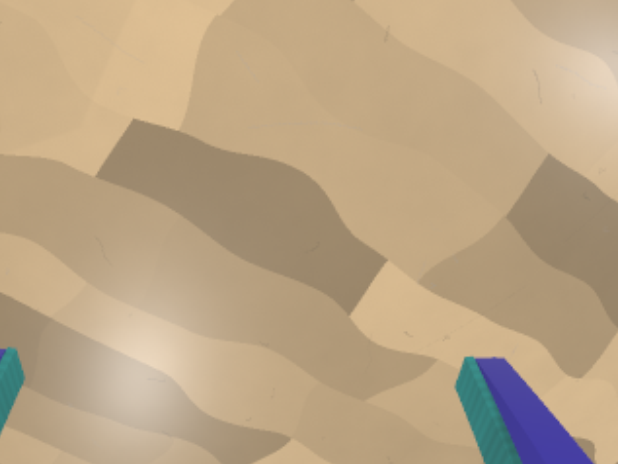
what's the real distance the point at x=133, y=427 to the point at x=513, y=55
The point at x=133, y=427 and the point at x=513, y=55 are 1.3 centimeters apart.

About 29.9 centimeters, going by the photo. Is 1.3 centimeters a typo?

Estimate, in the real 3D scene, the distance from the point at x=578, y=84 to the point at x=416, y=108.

8.7 centimeters

